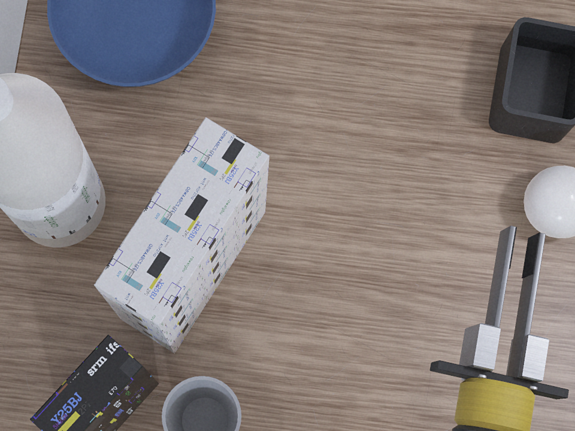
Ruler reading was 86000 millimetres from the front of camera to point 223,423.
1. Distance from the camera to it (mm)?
Roughly 1039 millimetres. The 86000 millimetres figure must have the wrong number or unit.
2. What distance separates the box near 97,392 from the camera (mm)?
about 877 millimetres
